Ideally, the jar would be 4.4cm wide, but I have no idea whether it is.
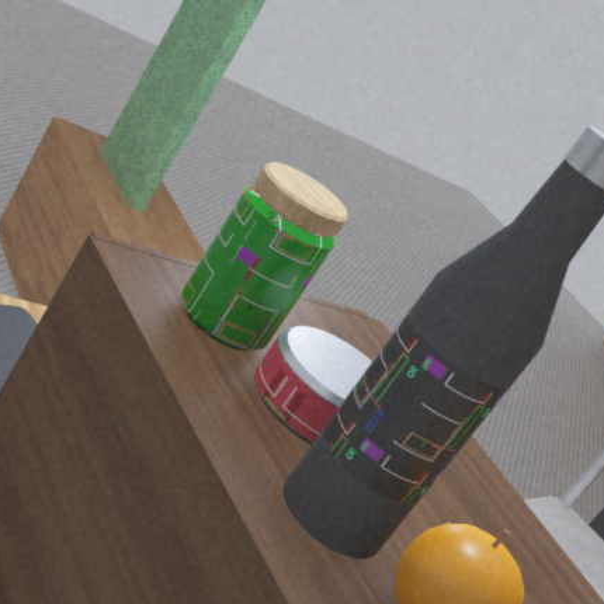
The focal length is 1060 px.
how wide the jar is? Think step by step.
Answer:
Distance: about 63.0 cm
Opposite edges: (219, 232), (306, 286)
Apparent size = sqrt((306 - 219)^2 + (286 - 232)^2) = 102 px
True size = distance * apparent size / focal length = 63.0 * 102 / 1060 = 6.1 cm
